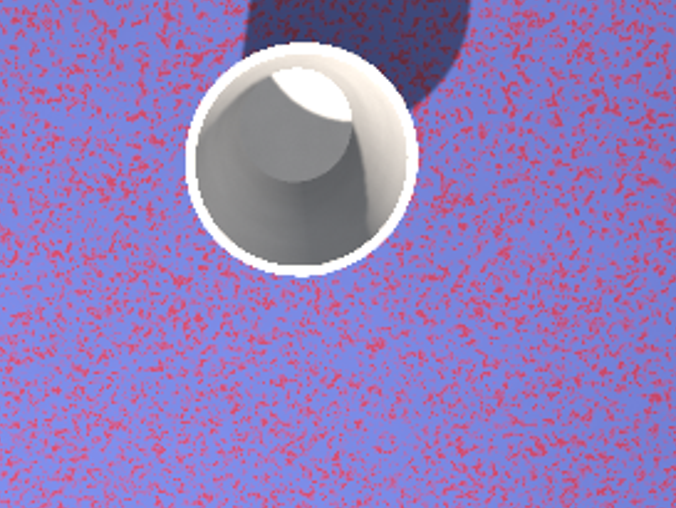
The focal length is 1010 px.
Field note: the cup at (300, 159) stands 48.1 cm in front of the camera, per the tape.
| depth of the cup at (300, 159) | 48.1 cm |
